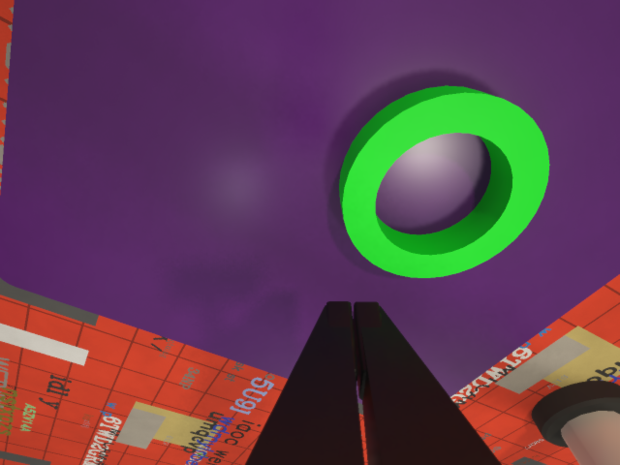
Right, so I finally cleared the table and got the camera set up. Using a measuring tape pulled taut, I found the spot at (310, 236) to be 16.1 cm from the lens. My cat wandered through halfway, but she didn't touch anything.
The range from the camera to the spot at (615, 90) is 12.6 cm.
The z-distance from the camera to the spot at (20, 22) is 11.3 cm.
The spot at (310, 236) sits 16.1 cm from the camera.
